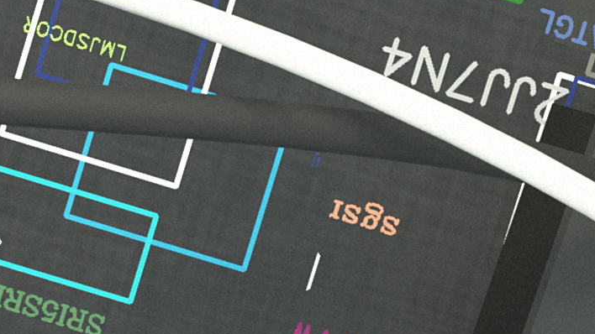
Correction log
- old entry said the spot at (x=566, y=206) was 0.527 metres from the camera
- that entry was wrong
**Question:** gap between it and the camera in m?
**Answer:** ~0.681 metres

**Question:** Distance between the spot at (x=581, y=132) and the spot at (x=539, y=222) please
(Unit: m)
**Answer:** ~0.037 metres

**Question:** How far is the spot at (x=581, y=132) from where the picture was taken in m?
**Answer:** ~0.697 metres

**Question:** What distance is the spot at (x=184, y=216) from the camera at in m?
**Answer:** ~0.778 metres

